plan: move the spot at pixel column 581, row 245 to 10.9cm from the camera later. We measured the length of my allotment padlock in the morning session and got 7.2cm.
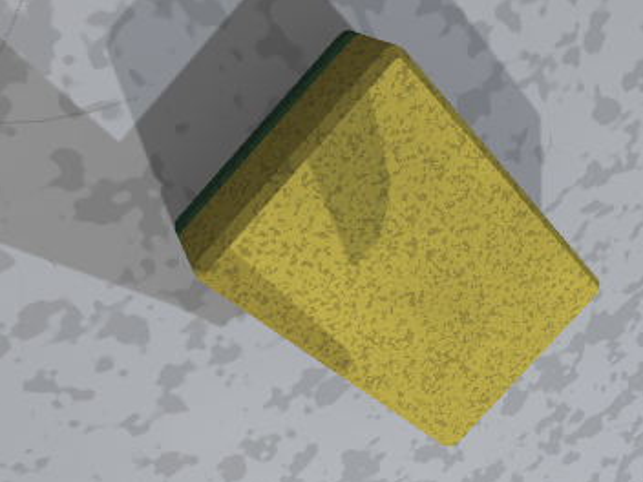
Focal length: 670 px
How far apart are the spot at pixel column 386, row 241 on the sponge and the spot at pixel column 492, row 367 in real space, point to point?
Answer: 5.1cm
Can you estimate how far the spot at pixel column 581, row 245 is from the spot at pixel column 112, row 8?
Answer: 14.4cm
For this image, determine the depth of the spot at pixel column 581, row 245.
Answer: 19.8cm
